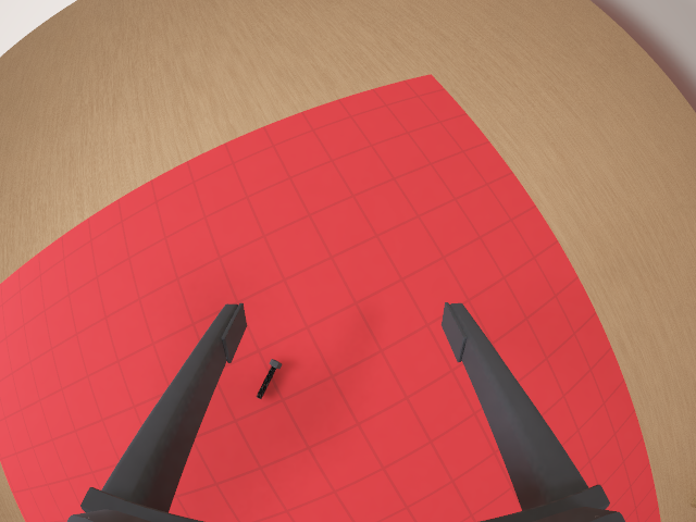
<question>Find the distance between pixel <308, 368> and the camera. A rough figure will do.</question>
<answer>0.18 m</answer>
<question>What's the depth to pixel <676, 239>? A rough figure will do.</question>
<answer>1.28 m</answer>
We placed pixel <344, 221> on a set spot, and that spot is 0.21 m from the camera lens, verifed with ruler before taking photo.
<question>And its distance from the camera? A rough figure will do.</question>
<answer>0.21 m</answer>
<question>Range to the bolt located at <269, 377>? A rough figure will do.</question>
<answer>0.17 m</answer>
